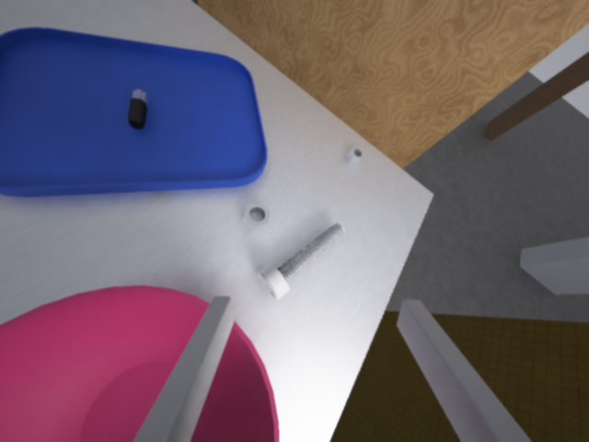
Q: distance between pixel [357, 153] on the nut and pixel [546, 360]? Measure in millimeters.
In the real scene, pixel [357, 153] on the nut and pixel [546, 360] are separated by 473 mm, point to point.
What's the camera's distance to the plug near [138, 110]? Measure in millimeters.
The camera is separated from the plug near [138, 110] by 216 mm.
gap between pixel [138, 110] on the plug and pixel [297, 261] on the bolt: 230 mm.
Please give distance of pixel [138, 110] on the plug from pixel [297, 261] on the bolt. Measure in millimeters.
The direct distance between pixel [138, 110] on the plug and pixel [297, 261] on the bolt works out to 230 mm.
